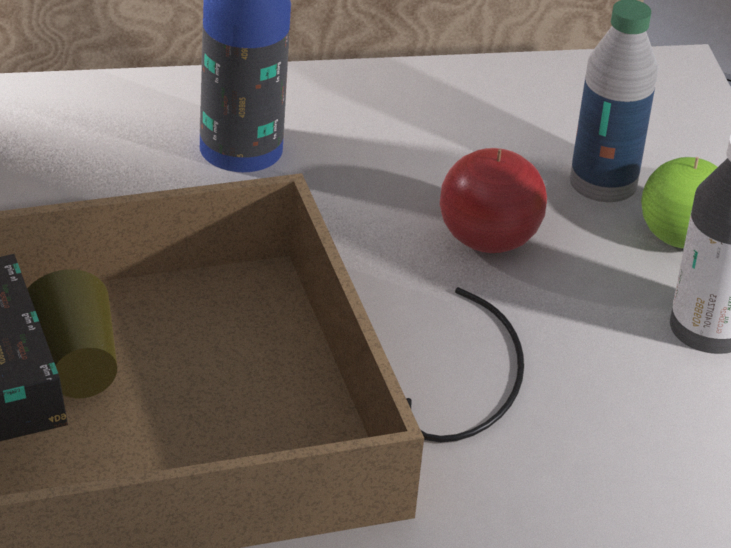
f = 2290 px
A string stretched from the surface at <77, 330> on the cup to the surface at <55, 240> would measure 12 centimetres.
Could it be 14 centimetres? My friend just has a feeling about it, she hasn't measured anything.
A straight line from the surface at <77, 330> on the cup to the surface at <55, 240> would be 12 centimetres long.
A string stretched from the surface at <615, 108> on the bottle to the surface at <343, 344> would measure 32 centimetres.
